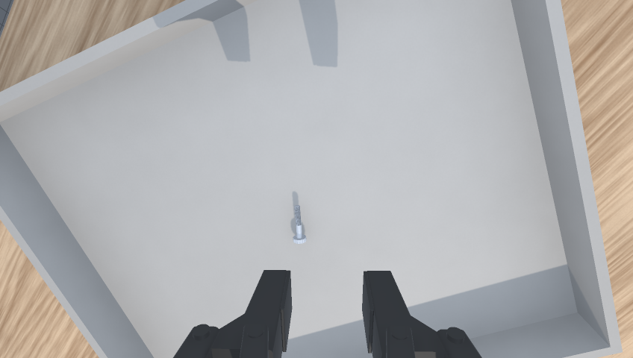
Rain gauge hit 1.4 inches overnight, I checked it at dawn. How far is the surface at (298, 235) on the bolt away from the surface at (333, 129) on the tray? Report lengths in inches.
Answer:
2.3
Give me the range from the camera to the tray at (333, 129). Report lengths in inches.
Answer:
6.7
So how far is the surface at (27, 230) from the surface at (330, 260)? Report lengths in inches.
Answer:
6.3
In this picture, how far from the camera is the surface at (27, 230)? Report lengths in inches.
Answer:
7
